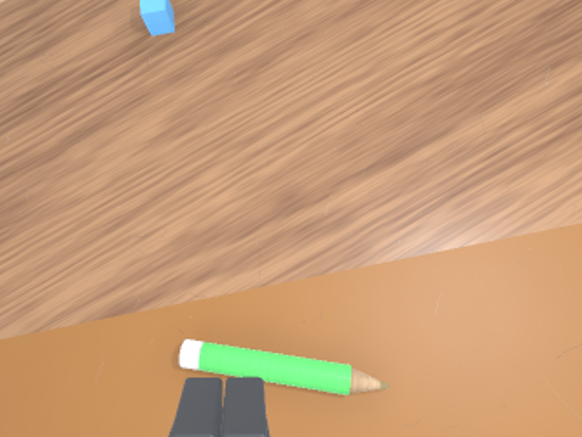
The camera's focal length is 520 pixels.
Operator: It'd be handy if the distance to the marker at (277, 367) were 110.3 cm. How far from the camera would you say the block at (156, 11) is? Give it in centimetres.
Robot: about 40.6 cm
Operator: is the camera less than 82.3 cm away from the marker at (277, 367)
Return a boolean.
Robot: true
